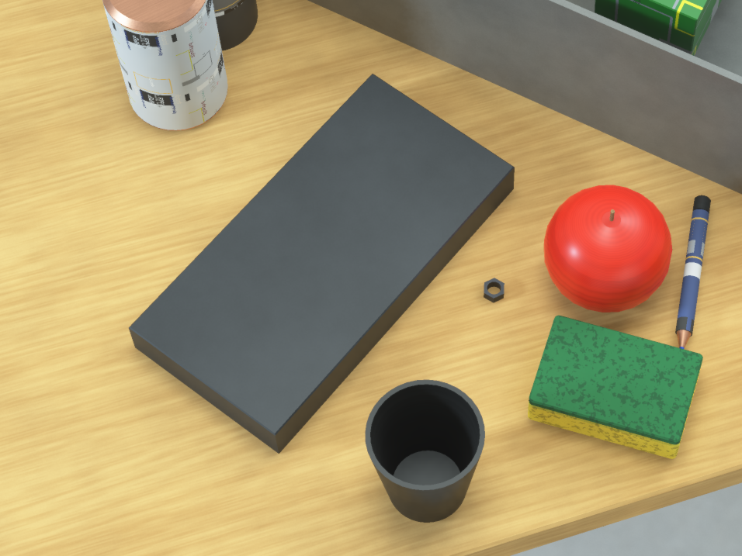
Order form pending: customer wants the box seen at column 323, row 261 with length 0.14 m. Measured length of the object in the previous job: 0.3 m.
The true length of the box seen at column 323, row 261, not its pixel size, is 0.24 m.
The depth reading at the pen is 1.27 m.
